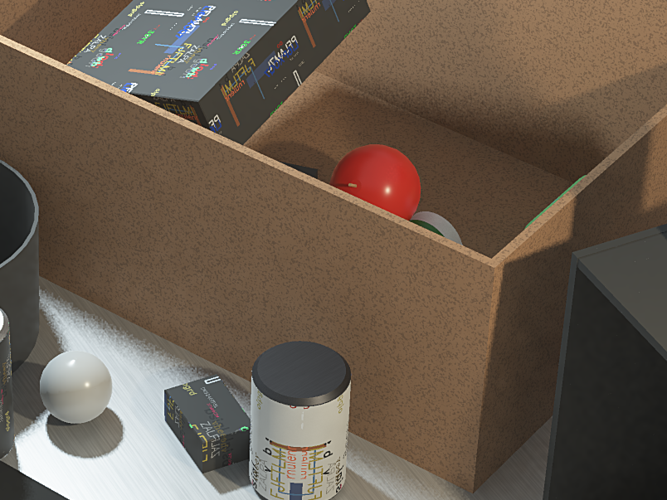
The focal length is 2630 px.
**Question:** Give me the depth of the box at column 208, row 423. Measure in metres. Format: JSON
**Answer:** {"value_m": 2.02}

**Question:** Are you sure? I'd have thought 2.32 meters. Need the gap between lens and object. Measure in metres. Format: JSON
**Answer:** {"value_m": 2.02}

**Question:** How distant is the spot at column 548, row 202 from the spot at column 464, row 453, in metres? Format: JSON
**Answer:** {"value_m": 0.38}

